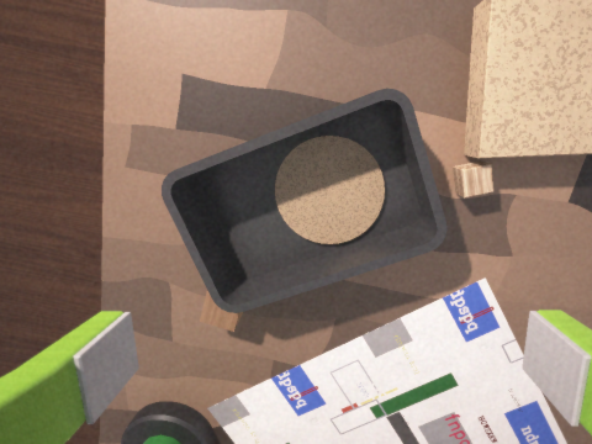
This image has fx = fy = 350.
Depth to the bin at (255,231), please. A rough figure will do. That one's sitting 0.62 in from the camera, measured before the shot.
Roughly 12 in. The 0.62 in figure must have the wrong number or unit.
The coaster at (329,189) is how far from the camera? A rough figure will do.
roughly 11 in
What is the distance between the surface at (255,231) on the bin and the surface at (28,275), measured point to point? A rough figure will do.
roughly 57 in
